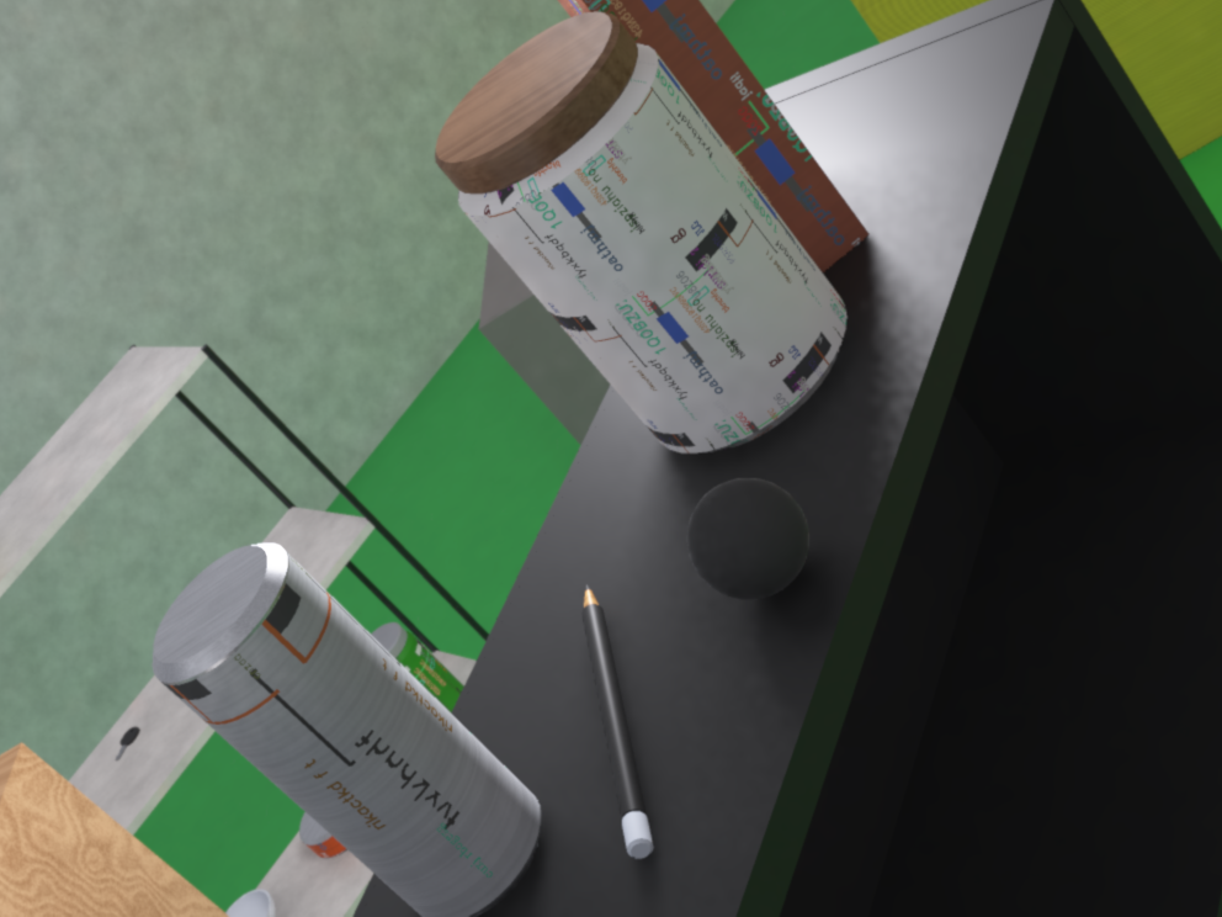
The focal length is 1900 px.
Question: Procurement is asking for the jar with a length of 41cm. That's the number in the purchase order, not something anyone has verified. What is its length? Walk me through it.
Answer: Depth ≈ 69.0 cm
Edge pixels: (504, 58), (779, 422)
Apparent size = √((779 − 504)² + (422 − 58)²) = 456 px
True size = depth × apparent size / focal length = 69.0 × 456 / 1900 = 16.6 cm
